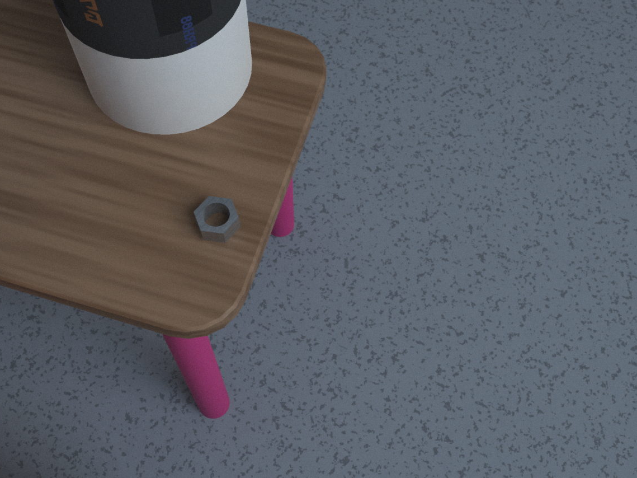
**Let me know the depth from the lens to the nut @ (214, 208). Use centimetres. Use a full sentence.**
Relative to the camera, the nut @ (214, 208) sits at a depth of 25.2cm.

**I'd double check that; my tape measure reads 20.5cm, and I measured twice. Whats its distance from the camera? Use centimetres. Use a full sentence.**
Along the camera's viewing axis, the nut @ (214, 208) is 20.5cm out.

